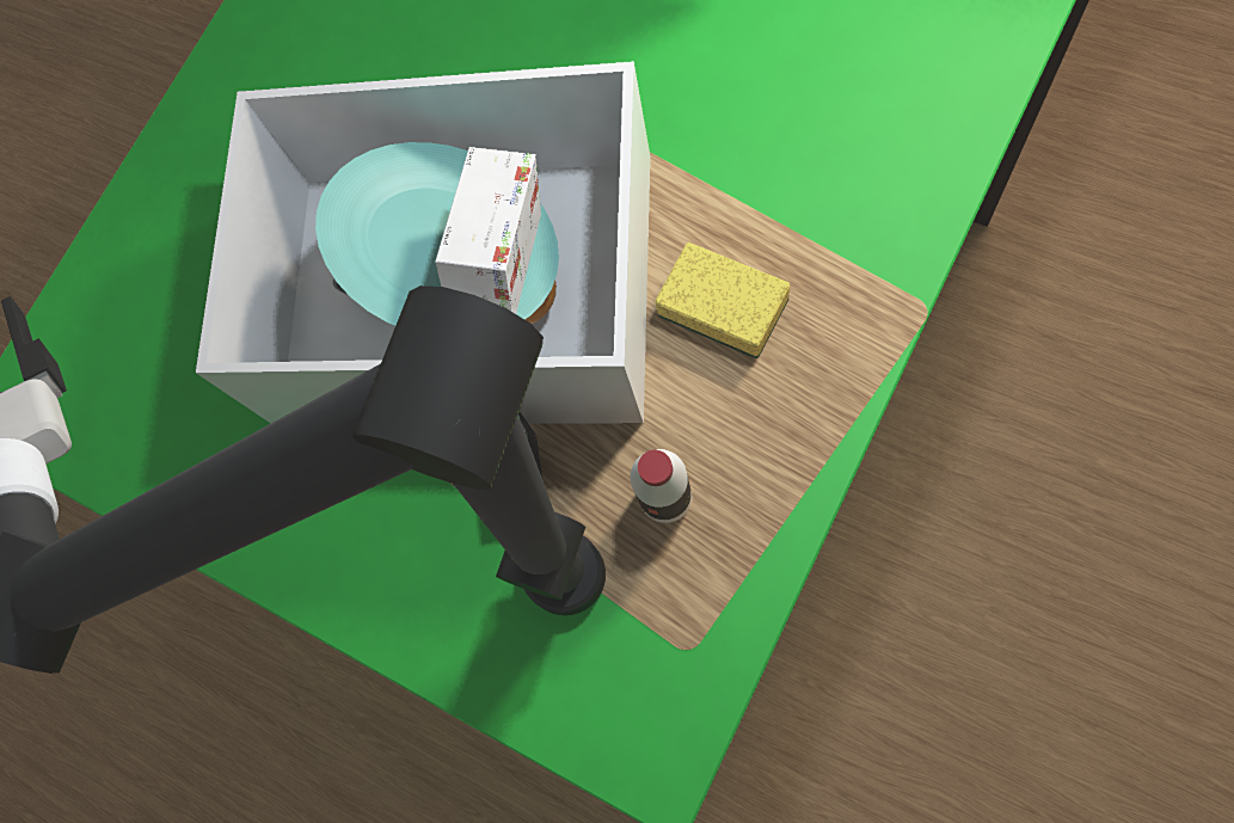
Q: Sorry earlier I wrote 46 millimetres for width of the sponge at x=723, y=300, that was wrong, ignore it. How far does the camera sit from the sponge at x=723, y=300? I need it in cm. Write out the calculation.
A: Physical span: about 8.0 cm
Endpoints: (706, 337), (737, 263)
Apparent span = sqrt((737 - 706)^2 + (337 - 263)^2) = 80 px
Focal length: about 1060 px
Depth = focal length * physical span / apparent span = 1060 * 8.0 / 80 = 106.0 cm
